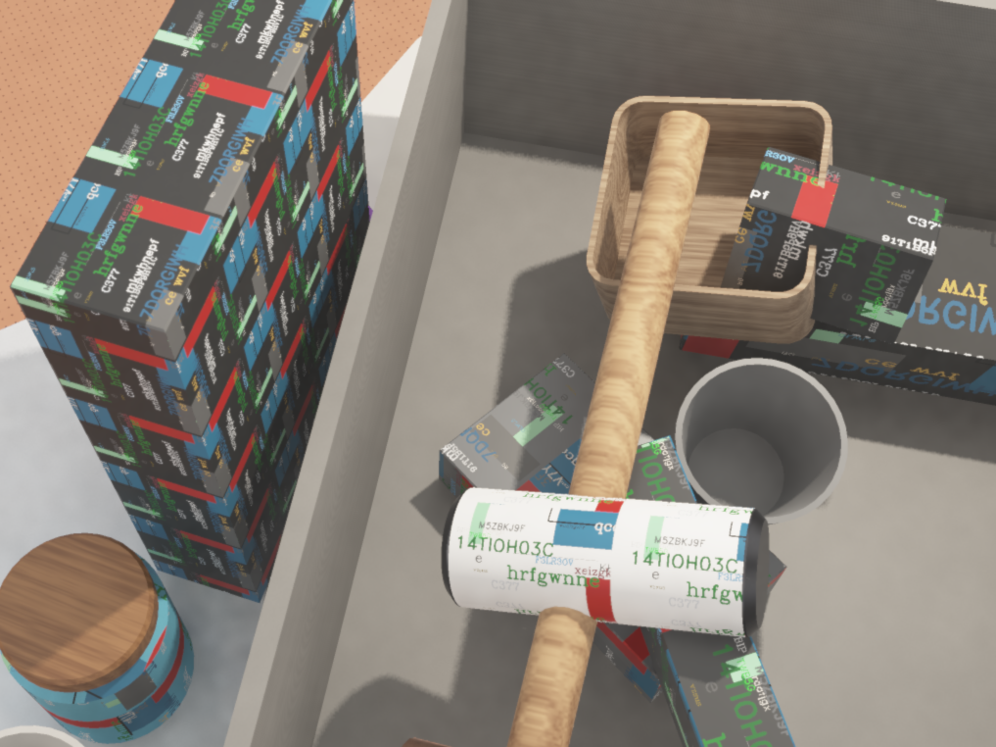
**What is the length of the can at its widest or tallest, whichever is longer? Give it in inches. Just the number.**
5.4

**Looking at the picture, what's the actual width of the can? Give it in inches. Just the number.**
2

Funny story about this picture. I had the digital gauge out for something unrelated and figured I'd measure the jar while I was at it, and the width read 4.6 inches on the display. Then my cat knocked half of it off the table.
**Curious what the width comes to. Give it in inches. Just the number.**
4.6

